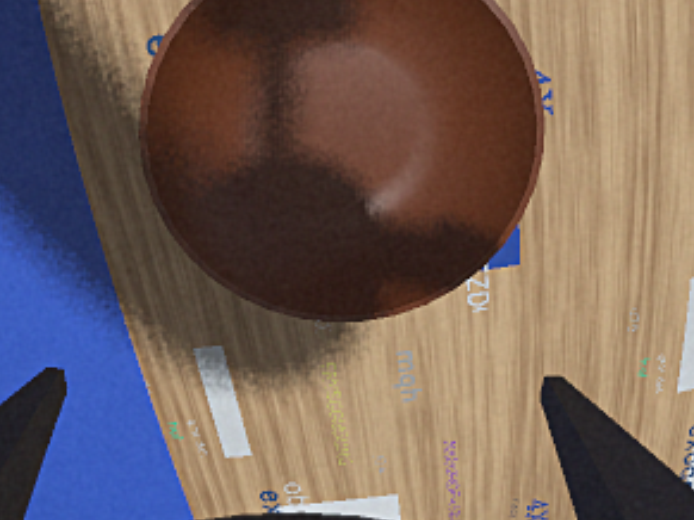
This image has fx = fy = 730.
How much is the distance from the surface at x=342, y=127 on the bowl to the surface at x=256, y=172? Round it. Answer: 0.04 metres.
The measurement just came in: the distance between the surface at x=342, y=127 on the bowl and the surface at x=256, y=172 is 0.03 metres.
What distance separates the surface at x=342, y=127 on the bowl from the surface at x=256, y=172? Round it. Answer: 0.03 metres.
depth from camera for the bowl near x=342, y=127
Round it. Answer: 0.22 metres.
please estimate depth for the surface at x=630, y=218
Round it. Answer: 0.24 metres.
